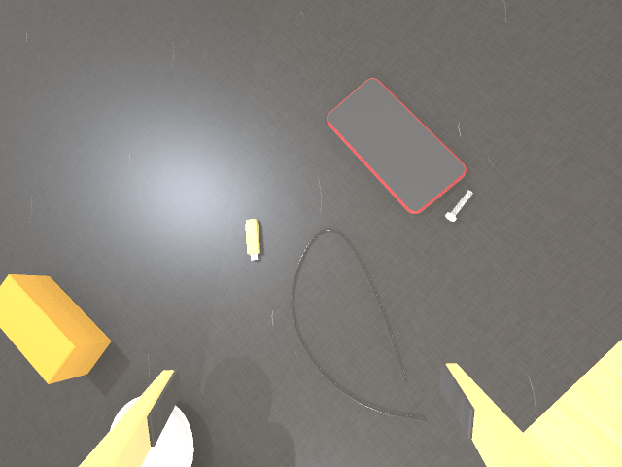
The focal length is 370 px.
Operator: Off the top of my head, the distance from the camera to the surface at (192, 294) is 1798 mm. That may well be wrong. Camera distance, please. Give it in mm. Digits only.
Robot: 434
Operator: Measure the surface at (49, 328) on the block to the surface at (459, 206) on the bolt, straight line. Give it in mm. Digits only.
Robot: 457
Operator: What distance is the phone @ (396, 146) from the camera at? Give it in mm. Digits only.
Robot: 398
